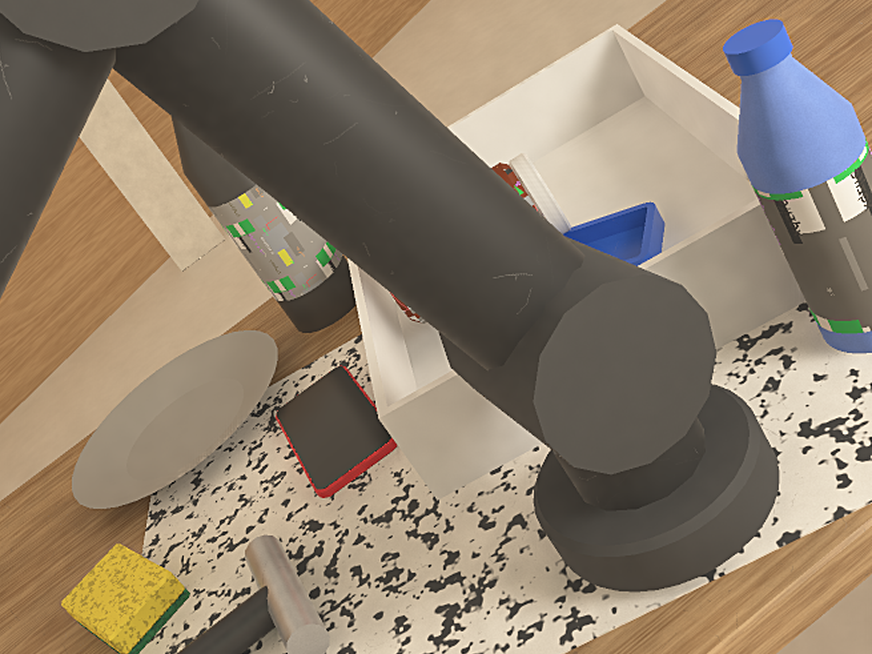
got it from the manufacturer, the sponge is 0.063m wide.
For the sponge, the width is 0.063m.
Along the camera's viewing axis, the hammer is 0.675m out.
